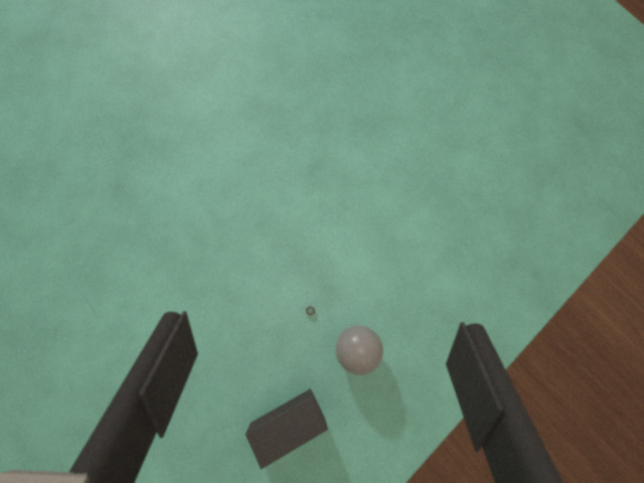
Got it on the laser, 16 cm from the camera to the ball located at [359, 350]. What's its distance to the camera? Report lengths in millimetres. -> 160 millimetres
